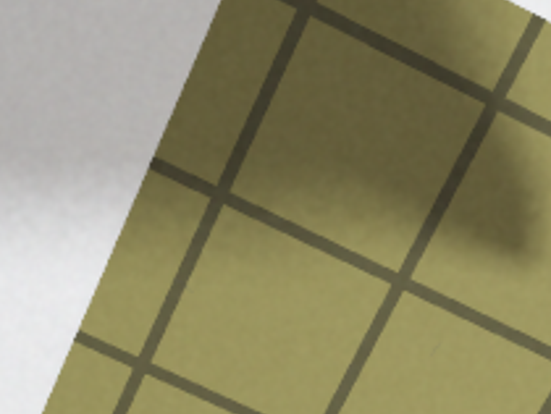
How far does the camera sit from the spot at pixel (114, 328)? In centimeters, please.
Approximately 19 cm.

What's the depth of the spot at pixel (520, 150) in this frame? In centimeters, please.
Approximately 17 cm.

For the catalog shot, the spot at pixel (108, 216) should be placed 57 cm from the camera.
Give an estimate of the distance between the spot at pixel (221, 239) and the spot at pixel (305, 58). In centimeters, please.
Approximately 4 cm.

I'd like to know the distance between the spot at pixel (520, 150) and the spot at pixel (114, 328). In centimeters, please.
Approximately 8 cm.

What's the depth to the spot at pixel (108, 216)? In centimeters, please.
Approximately 18 cm.

